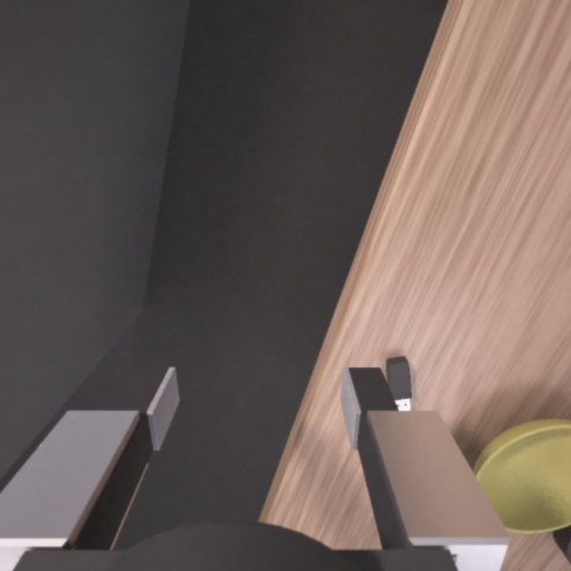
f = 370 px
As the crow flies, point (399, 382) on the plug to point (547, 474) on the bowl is 15.6 cm.
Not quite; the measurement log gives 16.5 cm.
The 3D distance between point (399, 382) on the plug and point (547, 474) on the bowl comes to 16.5 cm.
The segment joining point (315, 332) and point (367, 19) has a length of 82.8 cm.
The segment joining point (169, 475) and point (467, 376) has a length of 139.3 cm.
